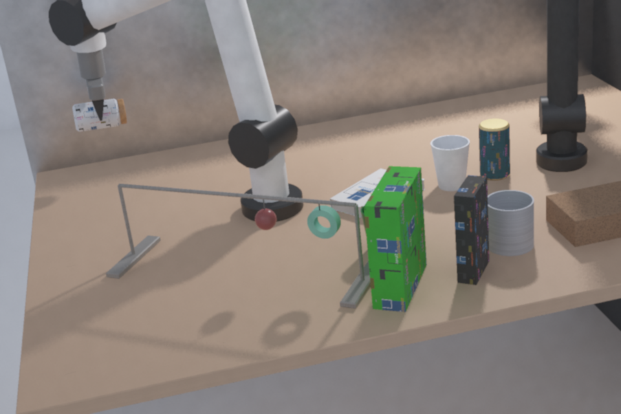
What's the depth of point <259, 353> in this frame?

~1.59 m

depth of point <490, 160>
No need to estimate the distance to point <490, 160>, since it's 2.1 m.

2.1 m

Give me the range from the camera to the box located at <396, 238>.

~1.62 m

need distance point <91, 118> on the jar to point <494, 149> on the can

~0.92 m

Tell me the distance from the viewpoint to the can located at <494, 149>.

~2.09 m

